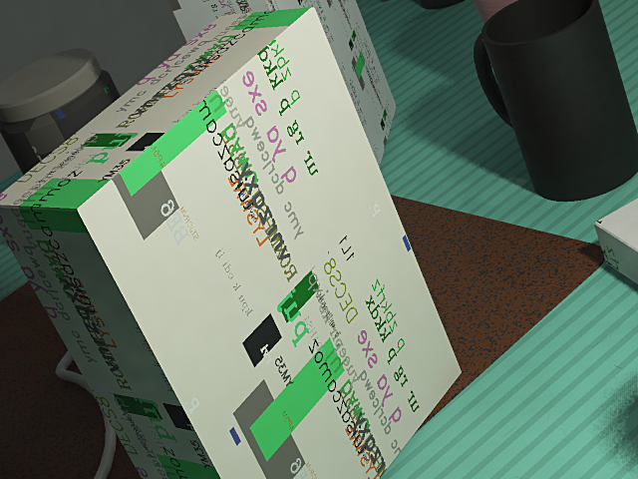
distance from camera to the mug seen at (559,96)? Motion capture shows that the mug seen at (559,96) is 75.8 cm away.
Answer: 75.8 cm
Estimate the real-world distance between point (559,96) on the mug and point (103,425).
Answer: 31.8 cm
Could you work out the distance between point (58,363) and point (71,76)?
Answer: 19.5 cm
